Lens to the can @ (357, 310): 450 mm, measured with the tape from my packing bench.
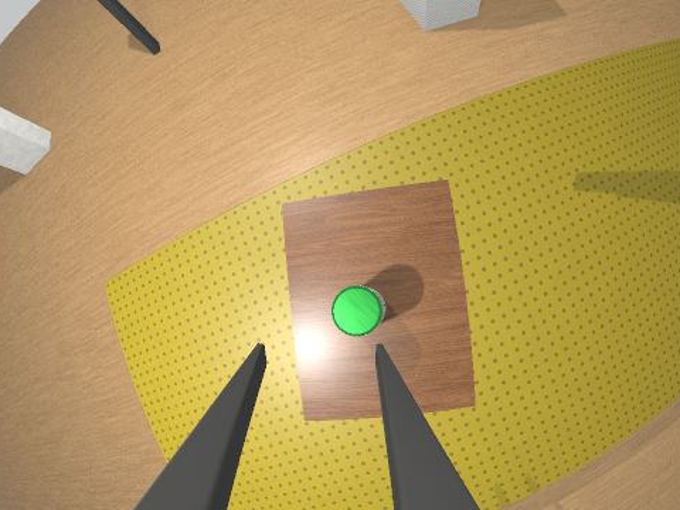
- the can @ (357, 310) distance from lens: 450 mm
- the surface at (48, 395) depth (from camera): 1568 mm
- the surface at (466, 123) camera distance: 577 mm
